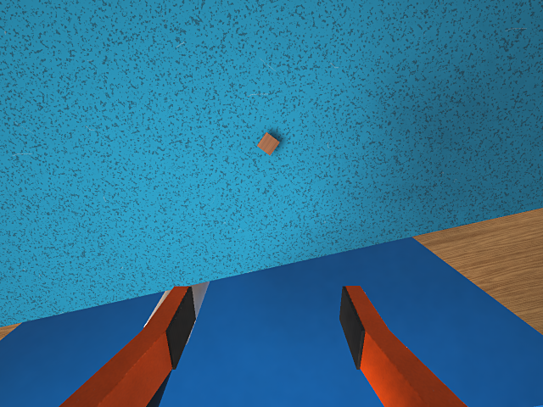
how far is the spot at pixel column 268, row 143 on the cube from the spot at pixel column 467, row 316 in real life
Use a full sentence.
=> Measured point to point, the spot at pixel column 268, row 143 on the cube and the spot at pixel column 467, row 316 are 638 mm apart.
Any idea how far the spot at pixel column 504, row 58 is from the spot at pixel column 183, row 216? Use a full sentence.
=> The straight-line distance between the spot at pixel column 504, row 58 and the spot at pixel column 183, row 216 is 552 mm.
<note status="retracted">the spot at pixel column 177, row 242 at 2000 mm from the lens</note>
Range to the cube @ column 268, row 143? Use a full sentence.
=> The distance between the lens and the cube @ column 268, row 143 is 357 mm.
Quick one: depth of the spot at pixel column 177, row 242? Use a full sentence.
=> The camera sees the spot at pixel column 177, row 242 at a depth of 429 mm.
